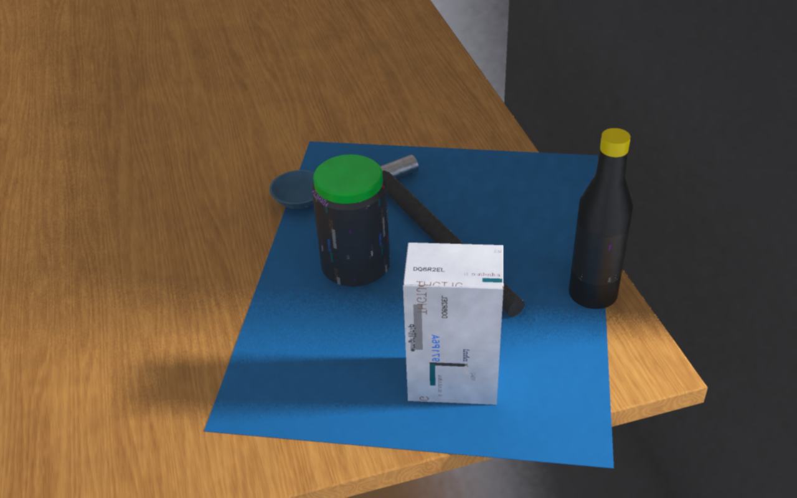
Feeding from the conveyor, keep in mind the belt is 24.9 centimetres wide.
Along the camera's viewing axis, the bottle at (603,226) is 102.1 centimetres out.
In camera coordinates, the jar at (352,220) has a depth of 107.1 centimetres.
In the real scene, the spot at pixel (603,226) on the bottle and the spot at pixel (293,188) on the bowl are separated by 47.4 centimetres, point to point.
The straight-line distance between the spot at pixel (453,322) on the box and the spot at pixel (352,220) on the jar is 21.6 centimetres.
